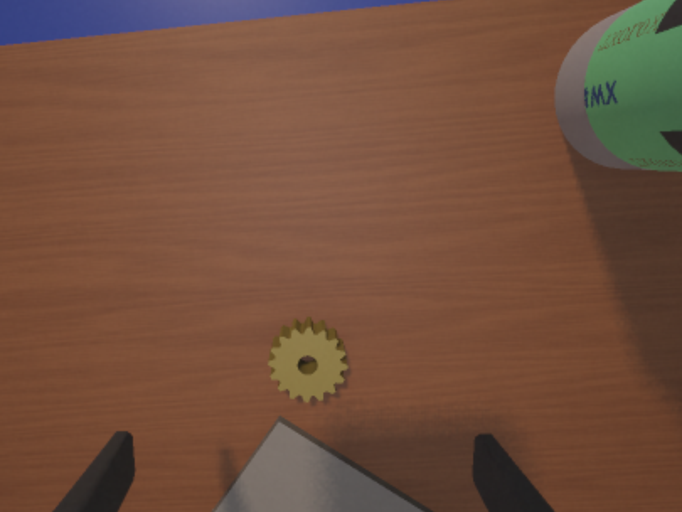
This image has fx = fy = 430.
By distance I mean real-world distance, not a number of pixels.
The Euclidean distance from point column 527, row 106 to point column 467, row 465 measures 12.7cm.
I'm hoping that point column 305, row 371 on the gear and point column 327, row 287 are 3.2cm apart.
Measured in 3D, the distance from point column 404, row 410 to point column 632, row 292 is 8.6cm.
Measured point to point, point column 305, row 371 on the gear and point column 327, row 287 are 2.9cm apart.
